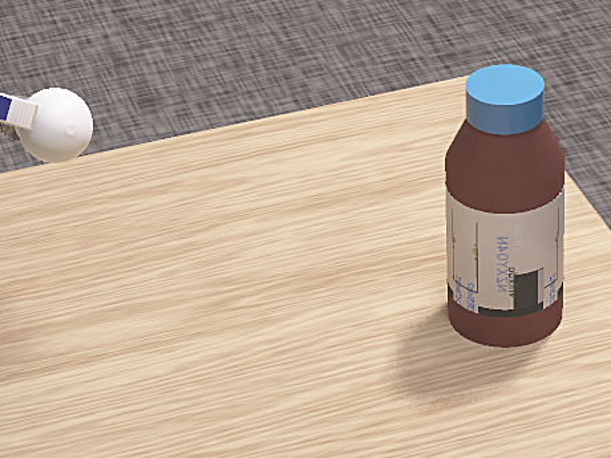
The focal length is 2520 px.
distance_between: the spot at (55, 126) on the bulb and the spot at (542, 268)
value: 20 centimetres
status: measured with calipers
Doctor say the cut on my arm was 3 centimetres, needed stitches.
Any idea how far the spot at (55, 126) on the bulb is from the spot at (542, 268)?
20 centimetres, as you mentioned.
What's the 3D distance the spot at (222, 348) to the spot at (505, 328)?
I get 11.2 centimetres.
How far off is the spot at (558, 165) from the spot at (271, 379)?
It comes to 13.8 centimetres.
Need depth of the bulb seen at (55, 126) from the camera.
That's 90 centimetres.
